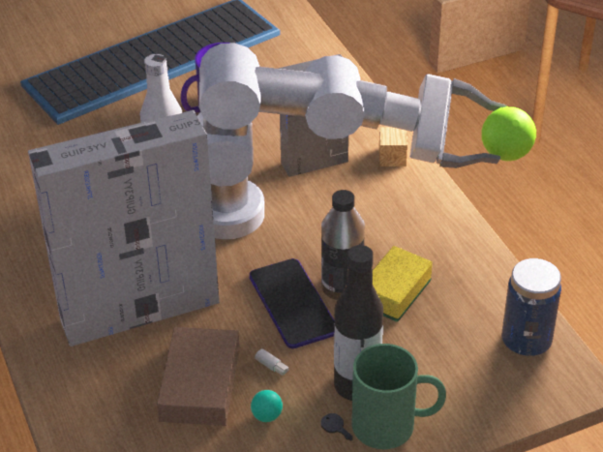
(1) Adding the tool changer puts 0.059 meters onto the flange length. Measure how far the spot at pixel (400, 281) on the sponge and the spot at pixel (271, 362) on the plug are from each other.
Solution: The distance from the spot at pixel (400, 281) on the sponge to the spot at pixel (271, 362) on the plug is 0.21 meters.
